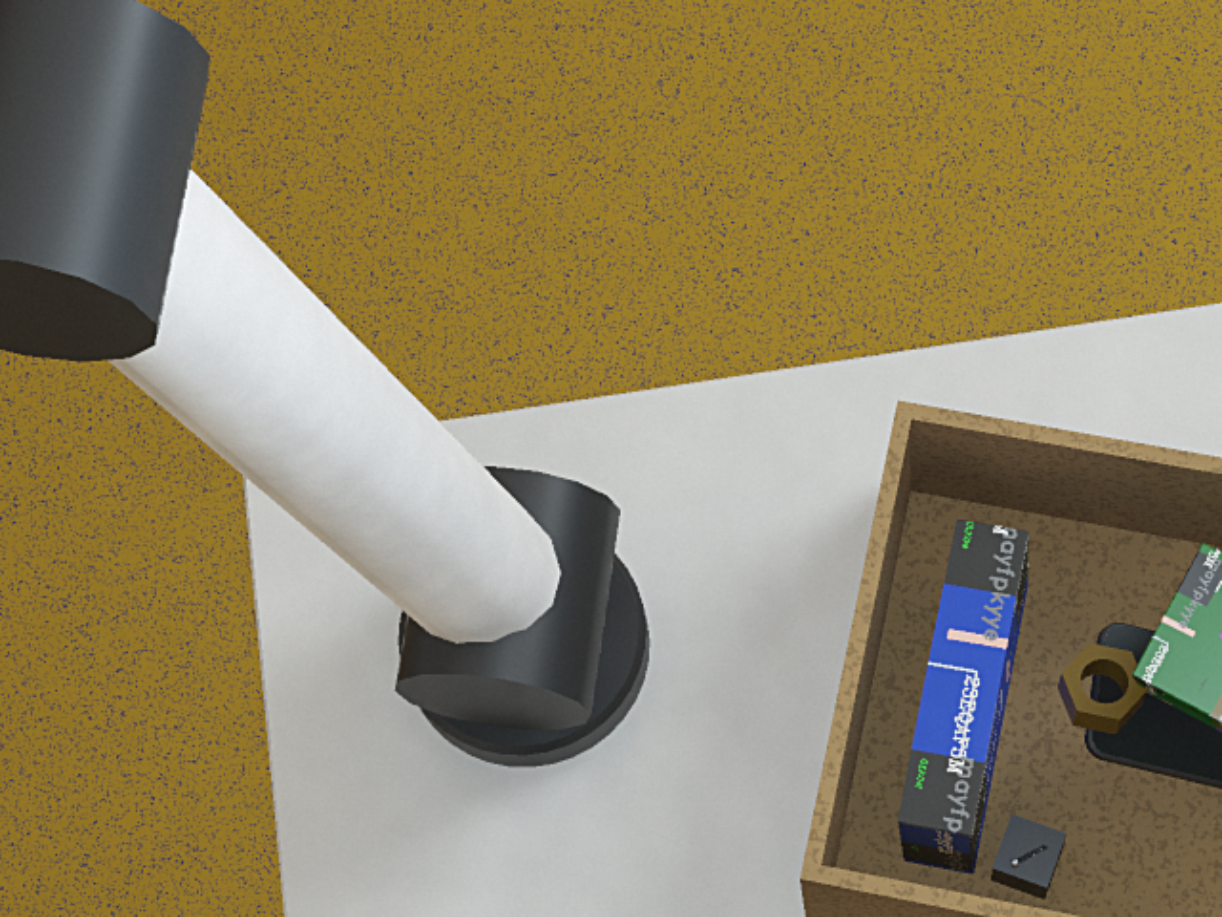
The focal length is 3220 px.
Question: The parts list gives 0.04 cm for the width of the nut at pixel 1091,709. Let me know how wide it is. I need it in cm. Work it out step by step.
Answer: 0.04 cm can't be right, so I'll go by the picture.
Distance from the camera ≈ 164.8 cm
Edge pixels: (1061, 680), (1145, 697)
Apparent size = sqrt((1145 - 1061)^2 + (697 - 680)^2) = 86 px
True size = distance from the camera * apparent size / focal length = 164.8 * 86 / 3220 = 4.4 cm
